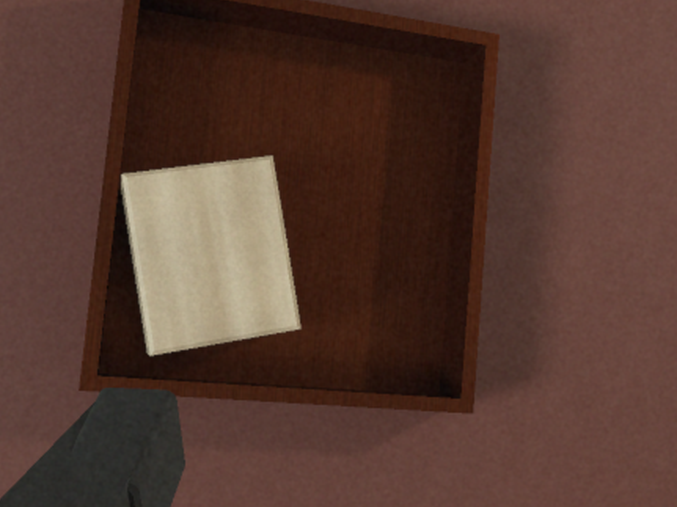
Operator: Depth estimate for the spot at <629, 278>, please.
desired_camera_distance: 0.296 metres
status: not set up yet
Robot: 0.344 metres
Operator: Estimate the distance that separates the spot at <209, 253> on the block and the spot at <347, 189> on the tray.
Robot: 0.06 metres
